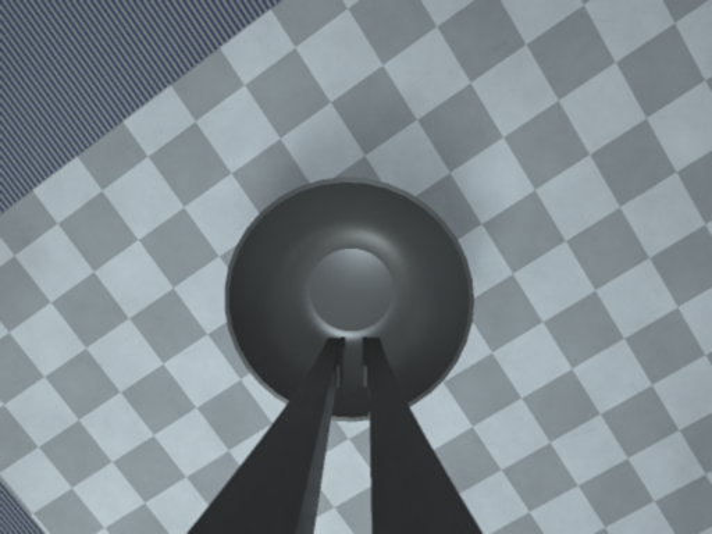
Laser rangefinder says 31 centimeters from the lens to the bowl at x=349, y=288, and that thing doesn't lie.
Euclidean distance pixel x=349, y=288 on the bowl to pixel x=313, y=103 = 14.8 centimeters.
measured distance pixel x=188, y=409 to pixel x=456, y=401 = 23.4 centimeters.
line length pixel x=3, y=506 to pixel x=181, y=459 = 160 centimeters.
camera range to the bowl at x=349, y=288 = 31 centimeters.
